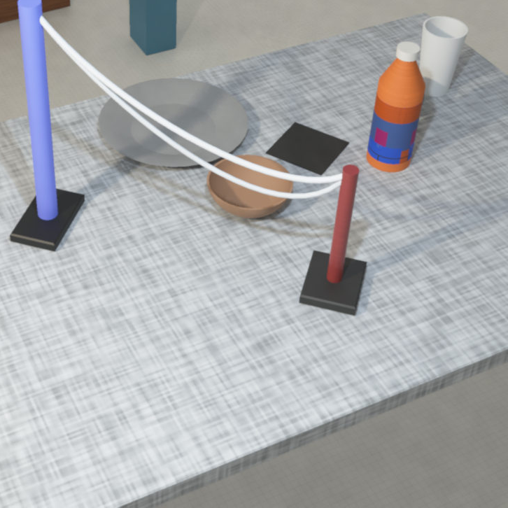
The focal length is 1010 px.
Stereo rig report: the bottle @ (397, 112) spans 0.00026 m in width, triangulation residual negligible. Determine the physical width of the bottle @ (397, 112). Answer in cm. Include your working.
0.00026 m can't be right, so I'll go by the picture.
Distance ≈ 139.4 cm
Endpoints: (375, 102), (420, 110)
Span in pixels = √((420 - 375)² + (110 - 102)²) = 46 px
Actual span = distance · span in pixels / focal length = 139.4 · 46 / 1010 = 6.3 cm
